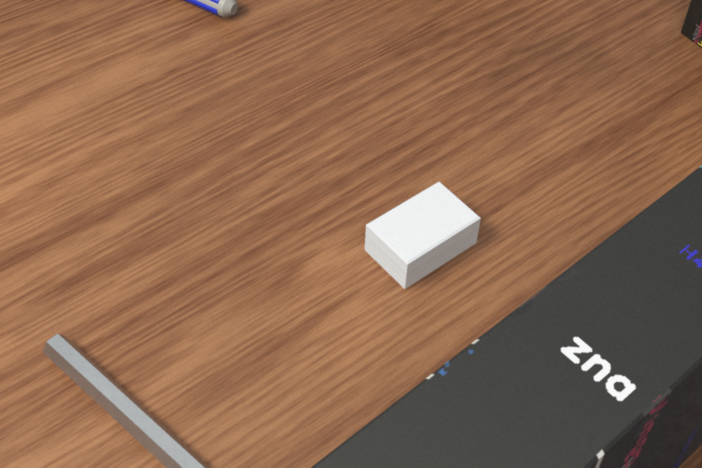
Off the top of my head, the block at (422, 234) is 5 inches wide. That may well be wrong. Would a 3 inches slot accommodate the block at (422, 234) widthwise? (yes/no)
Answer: yes
